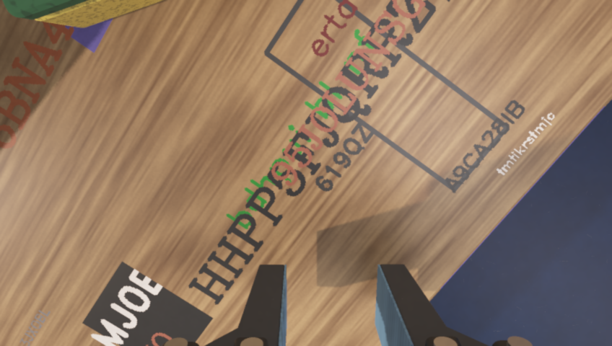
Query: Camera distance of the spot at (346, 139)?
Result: ~12.7 cm
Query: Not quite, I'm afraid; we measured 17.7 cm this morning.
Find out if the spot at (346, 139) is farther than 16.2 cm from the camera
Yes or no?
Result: yes
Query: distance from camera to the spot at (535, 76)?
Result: ~16.8 cm
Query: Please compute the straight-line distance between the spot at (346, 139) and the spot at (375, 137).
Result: ~1.3 cm
